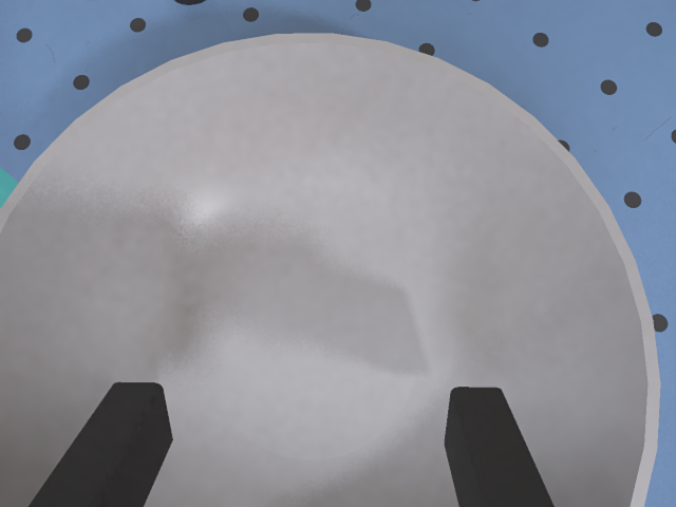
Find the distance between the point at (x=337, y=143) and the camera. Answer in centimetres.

15.1 cm

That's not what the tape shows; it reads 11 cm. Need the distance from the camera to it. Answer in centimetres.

11 cm

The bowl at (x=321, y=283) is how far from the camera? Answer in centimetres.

11.5 cm

